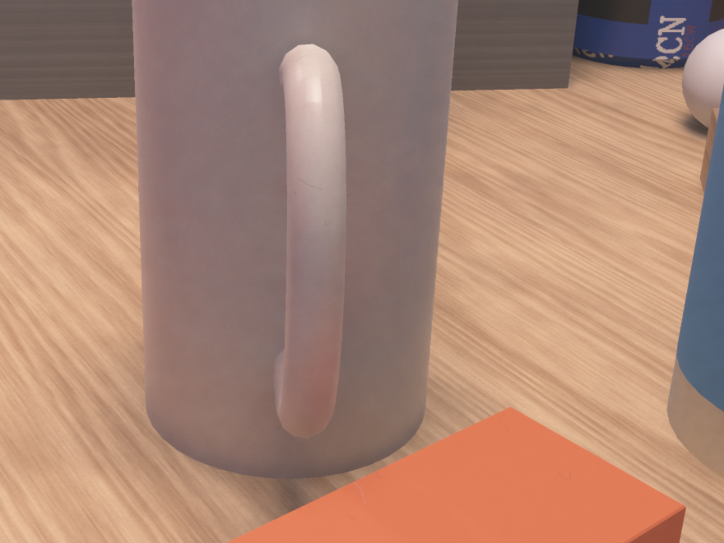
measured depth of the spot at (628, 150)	45.7 cm
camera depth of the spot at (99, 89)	48.4 cm
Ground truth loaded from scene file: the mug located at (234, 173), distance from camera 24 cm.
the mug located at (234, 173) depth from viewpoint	24 cm
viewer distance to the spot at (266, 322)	25.3 cm
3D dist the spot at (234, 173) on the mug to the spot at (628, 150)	25.8 cm
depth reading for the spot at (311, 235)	20.5 cm
